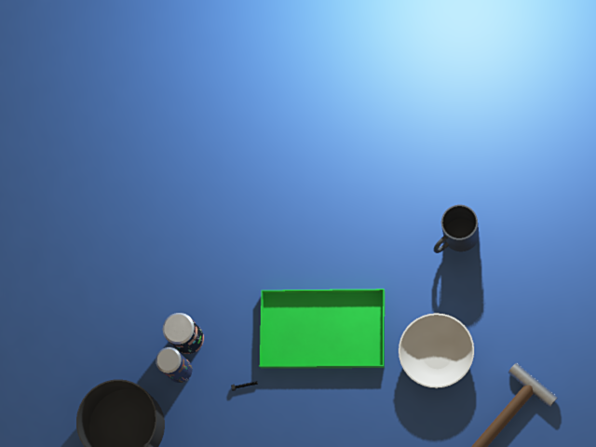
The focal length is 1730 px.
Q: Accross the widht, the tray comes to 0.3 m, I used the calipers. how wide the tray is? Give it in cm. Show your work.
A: Real size ≈ 30.0 cm (from the question)
Answer: 30.0 cm
